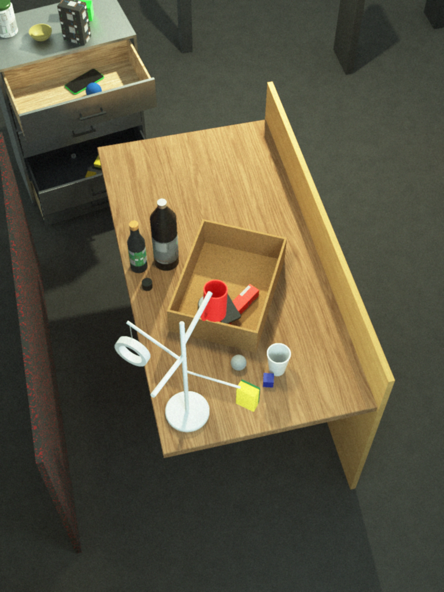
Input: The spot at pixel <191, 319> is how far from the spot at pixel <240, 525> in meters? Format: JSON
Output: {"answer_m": 0.88}
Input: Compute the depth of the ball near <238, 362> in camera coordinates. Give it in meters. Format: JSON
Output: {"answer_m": 2.61}
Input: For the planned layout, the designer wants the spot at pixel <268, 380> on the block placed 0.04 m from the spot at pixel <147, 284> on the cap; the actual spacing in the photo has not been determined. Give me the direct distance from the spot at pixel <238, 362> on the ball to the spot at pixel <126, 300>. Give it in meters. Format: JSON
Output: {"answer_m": 1.11}
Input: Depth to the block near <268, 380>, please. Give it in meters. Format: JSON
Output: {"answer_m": 2.59}
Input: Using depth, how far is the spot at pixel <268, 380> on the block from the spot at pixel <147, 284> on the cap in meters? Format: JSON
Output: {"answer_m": 0.55}
